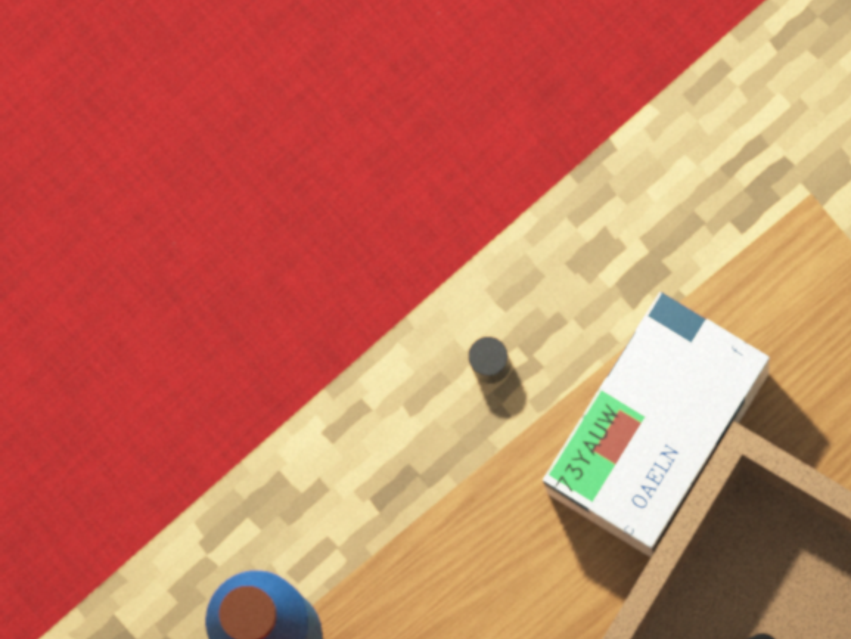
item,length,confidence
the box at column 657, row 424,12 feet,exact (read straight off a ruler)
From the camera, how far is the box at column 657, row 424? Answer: approx. 9.7 feet
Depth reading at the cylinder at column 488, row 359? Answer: approx. 9.8 feet
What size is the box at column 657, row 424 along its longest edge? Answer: It looks closer to 0.4 feet, so I'd double-check that 12 feet.
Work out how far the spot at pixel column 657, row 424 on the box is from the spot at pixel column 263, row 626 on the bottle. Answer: approx. 0.8 feet
